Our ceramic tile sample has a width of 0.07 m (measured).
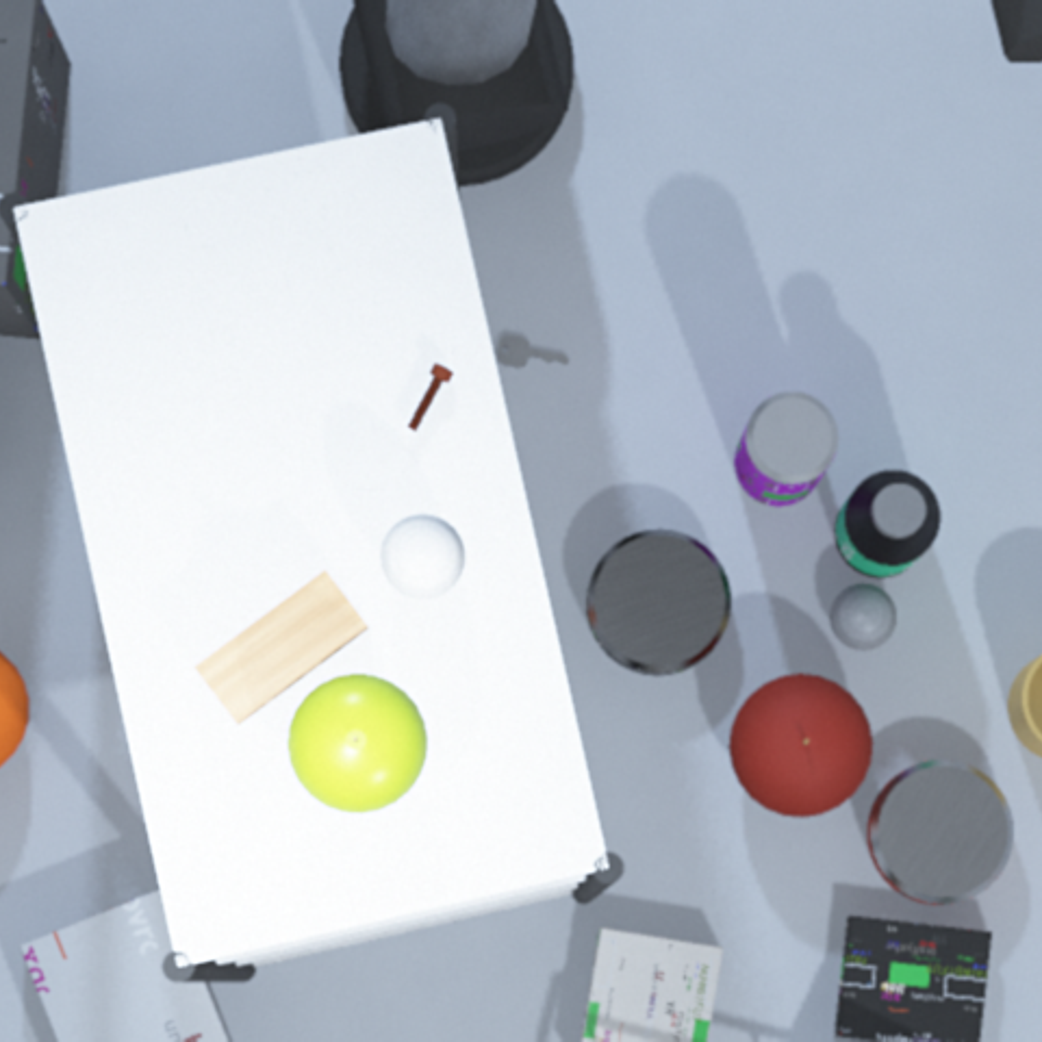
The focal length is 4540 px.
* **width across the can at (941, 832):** 0.09 m
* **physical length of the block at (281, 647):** 0.07 m
